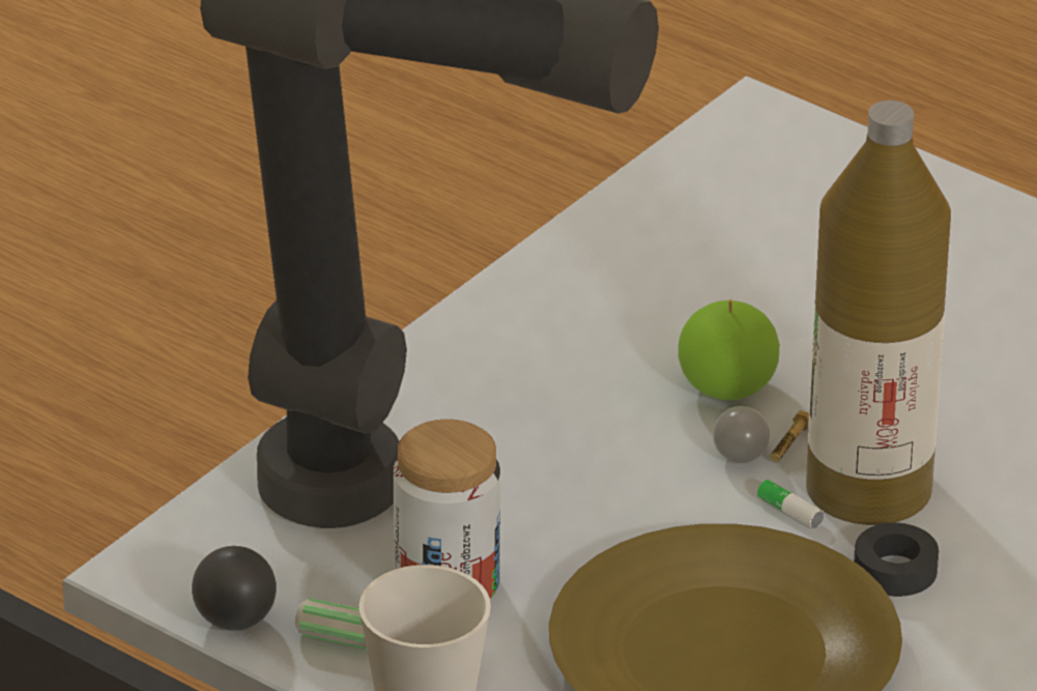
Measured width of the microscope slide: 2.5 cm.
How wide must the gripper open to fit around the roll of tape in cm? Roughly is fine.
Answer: 6 cm
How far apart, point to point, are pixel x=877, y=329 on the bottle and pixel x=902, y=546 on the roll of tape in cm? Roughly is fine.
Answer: The distance is about 16 cm.
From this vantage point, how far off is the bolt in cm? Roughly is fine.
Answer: Somewhere near 379 cm.
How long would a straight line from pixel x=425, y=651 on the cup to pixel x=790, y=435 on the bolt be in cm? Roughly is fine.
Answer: It's about 43 cm.
